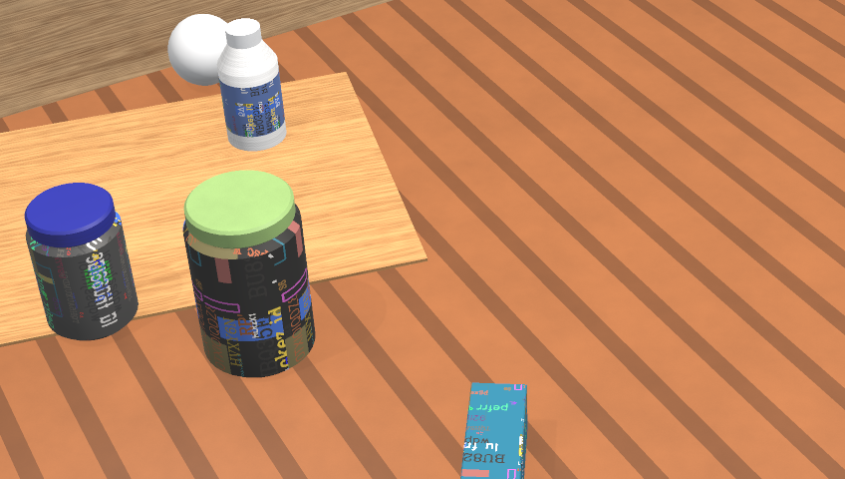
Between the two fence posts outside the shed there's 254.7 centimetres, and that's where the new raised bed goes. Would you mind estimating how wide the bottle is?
About 5.1 centimetres
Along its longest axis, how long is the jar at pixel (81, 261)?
About 11.9 centimetres
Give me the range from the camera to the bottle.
About 131.6 centimetres
